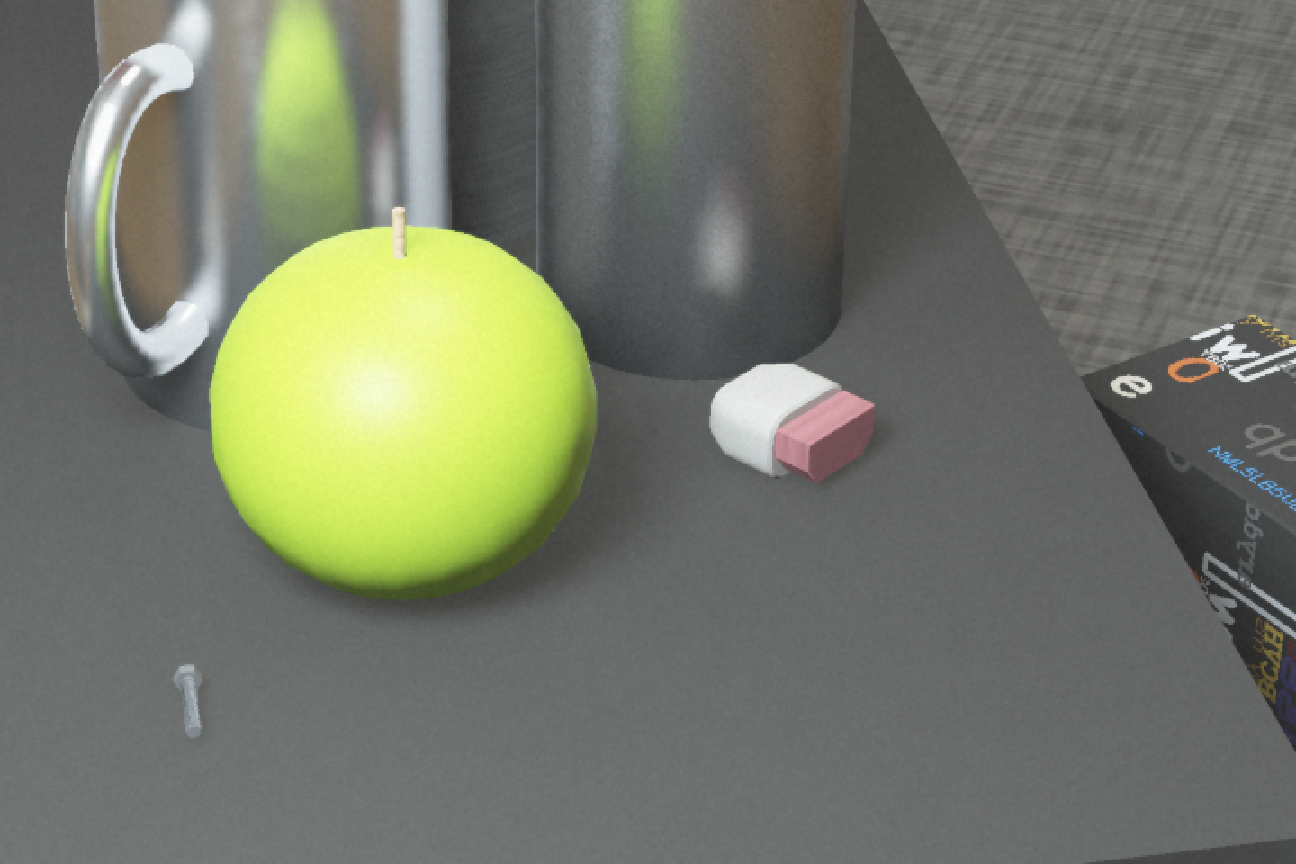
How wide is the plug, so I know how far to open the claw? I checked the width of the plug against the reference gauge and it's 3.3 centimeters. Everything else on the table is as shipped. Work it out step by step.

Physical size ≈ 3.3 cm (as stated)
So the width is 3.3 cm.
